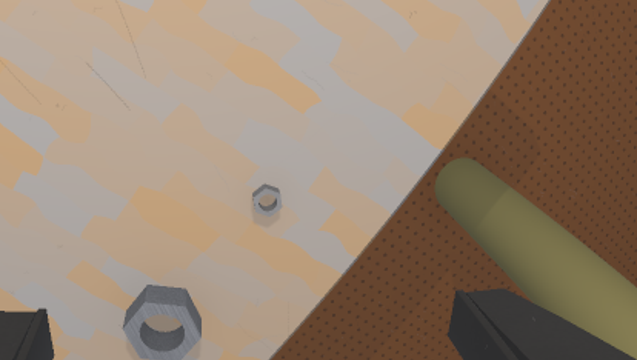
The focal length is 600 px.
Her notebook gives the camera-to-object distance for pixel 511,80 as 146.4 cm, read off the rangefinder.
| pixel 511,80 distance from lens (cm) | 146.4 |
